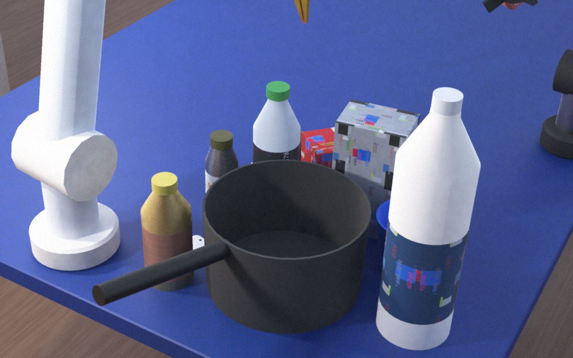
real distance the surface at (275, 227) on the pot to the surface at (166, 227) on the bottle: 19.7cm
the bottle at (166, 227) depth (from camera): 102.4cm
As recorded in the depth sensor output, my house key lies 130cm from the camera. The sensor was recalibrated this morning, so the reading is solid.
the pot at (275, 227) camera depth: 117.6cm
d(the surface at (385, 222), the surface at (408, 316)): 17.2cm
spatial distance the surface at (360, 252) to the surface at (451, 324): 14.4cm
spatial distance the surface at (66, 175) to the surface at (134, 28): 74.1cm
